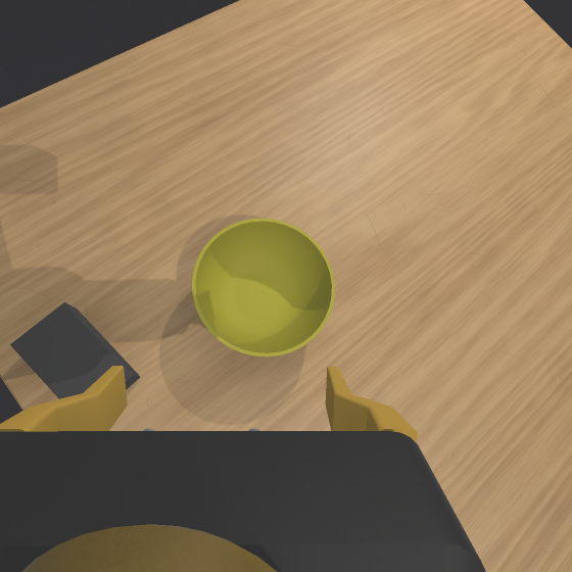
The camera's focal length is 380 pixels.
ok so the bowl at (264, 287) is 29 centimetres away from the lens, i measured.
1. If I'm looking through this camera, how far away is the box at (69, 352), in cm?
23.7
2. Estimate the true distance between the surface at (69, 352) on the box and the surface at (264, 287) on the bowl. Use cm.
13.5
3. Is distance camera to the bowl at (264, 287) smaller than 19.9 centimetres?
no
